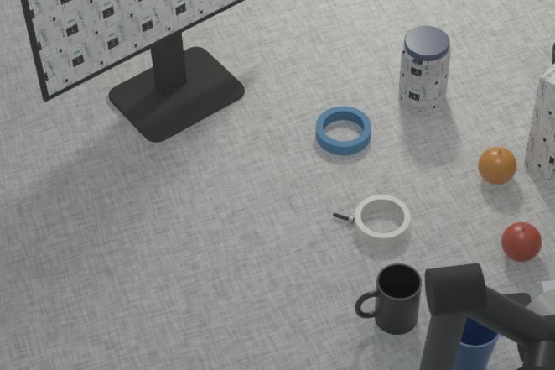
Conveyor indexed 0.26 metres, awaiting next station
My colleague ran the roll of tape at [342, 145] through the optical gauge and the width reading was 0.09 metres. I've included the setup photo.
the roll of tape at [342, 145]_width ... 0.09 metres
